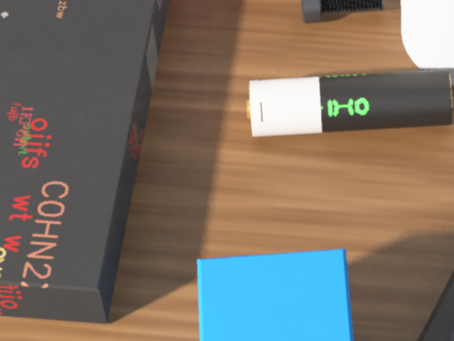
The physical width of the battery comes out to 18 mm.
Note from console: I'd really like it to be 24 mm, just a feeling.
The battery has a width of 18 mm.
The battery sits 668 mm from the camera.
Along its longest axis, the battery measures 66 mm.
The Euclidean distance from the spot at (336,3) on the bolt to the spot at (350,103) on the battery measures 49 mm.
